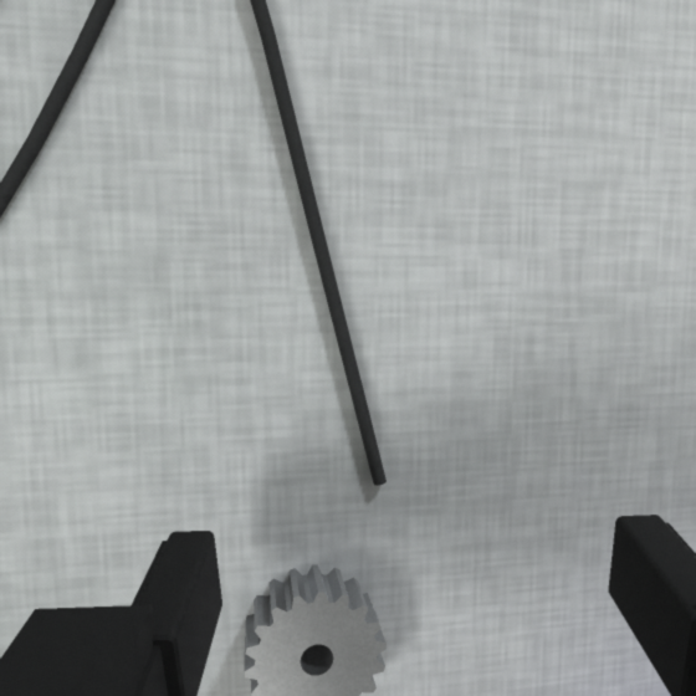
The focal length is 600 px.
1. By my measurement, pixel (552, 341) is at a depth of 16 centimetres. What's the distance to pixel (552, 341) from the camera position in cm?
16 cm.
